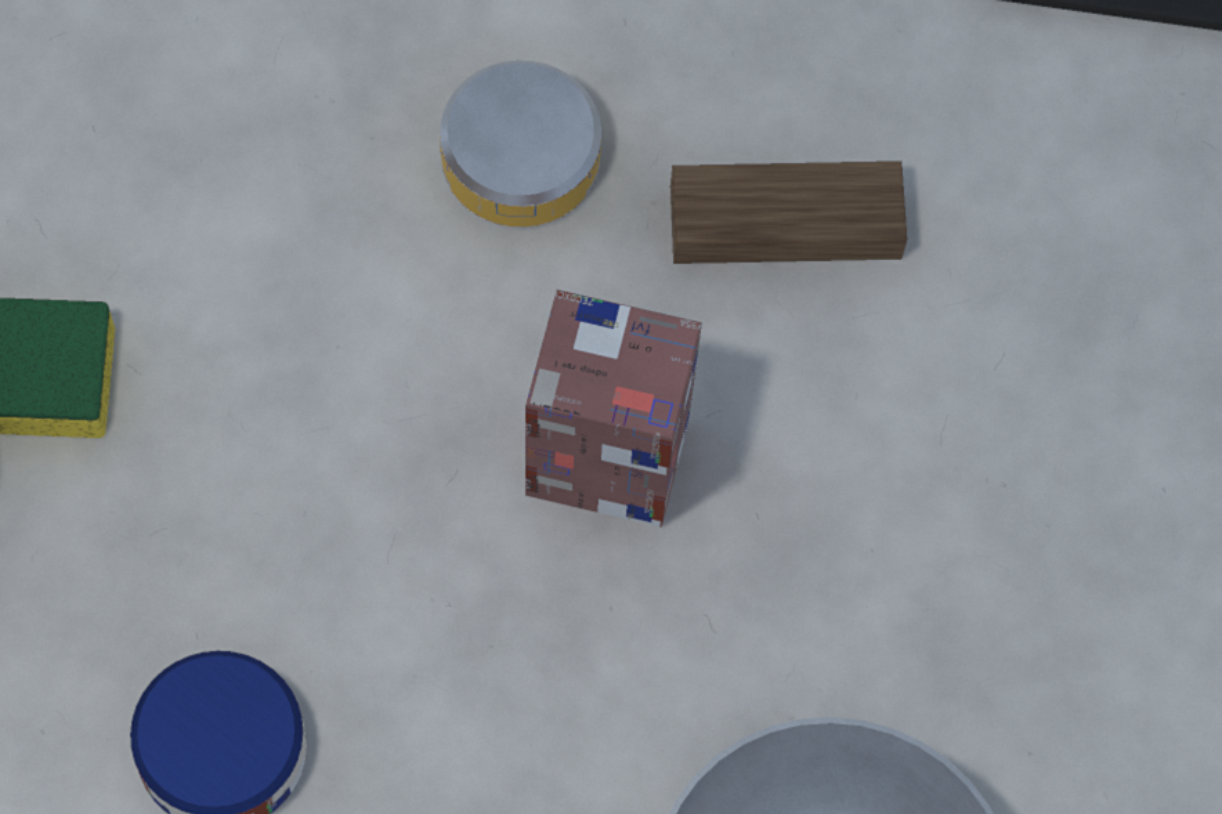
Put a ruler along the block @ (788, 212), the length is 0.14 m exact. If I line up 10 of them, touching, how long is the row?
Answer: 1.4 m
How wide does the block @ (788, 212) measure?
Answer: Roughly 0.06 m
